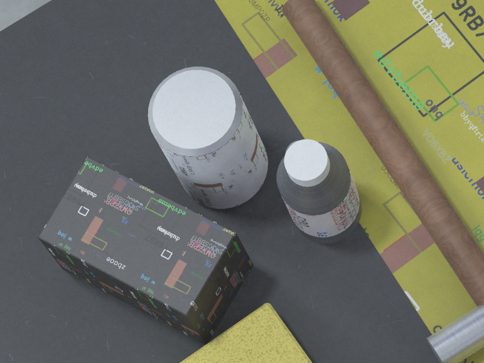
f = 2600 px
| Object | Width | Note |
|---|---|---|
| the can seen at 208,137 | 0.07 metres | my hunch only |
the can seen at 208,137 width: 0.06 metres
